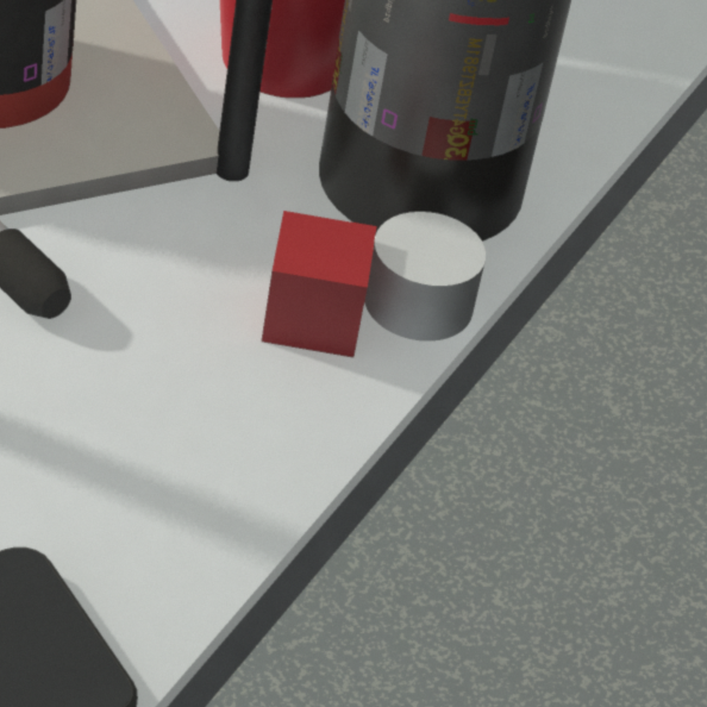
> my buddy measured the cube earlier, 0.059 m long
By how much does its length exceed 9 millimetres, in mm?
50 millimetres
